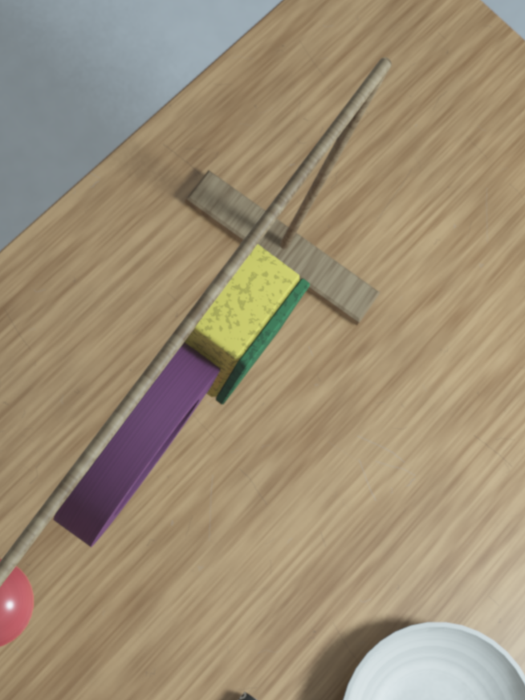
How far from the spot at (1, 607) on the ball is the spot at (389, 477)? 40.3cm
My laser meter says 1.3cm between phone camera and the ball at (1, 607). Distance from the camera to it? About 57.4cm, going by the photo. Is 1.3cm a typo?
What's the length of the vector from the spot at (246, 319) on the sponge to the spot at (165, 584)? 29.8cm
